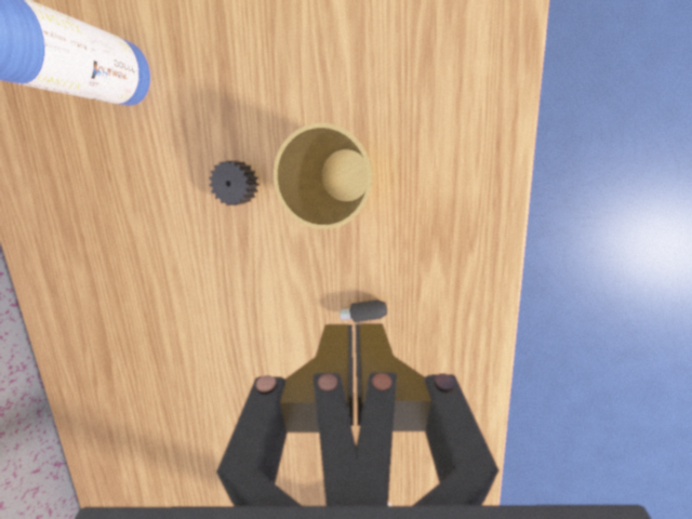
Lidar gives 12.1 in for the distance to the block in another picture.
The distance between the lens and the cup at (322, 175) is 12.4 in.
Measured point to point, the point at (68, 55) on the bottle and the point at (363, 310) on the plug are 12.5 in apart.
